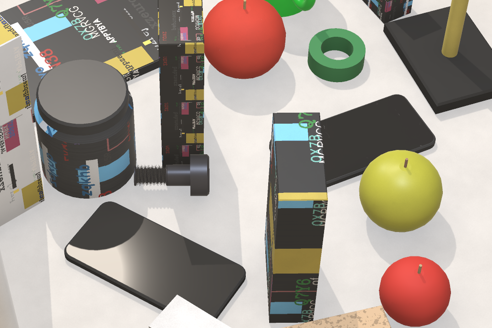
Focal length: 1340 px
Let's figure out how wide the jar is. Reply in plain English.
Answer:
Just about 8.5cm.
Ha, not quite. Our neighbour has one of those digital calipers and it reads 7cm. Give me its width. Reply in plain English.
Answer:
7cm wide.
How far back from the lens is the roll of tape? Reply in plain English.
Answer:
106.7cm from the camera.
